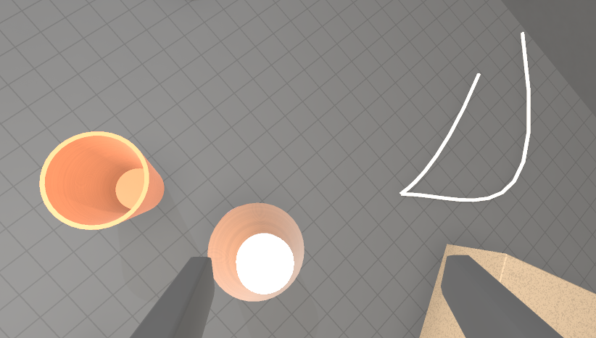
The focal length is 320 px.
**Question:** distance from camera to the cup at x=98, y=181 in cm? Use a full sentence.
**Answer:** The cup at x=98, y=181 is at a depth of 27.6 cm.

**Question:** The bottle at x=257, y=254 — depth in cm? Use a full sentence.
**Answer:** Seen from the camera, the bottle at x=257, y=254 lies at a depth of 16.6 cm.

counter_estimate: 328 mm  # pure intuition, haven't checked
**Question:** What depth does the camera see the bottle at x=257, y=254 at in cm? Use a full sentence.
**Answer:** The depth of the bottle at x=257, y=254 is 16.6 cm.

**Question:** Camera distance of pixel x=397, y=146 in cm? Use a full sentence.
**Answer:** Measured from the camera, pixel x=397, y=146 is 38.2 cm away.

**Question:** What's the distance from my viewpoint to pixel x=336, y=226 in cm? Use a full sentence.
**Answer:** The range from the camera to pixel x=336, y=226 is 35.4 cm.

